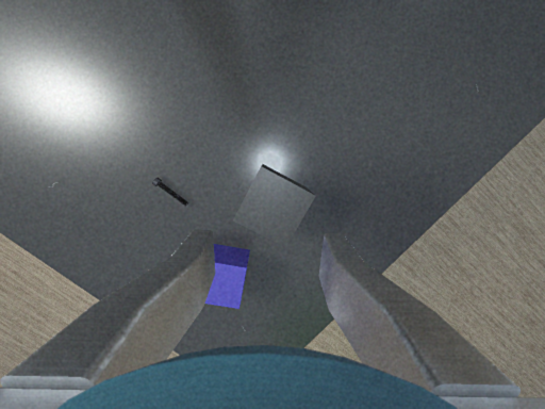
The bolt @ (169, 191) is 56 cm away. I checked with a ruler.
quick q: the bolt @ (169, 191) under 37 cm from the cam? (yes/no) no
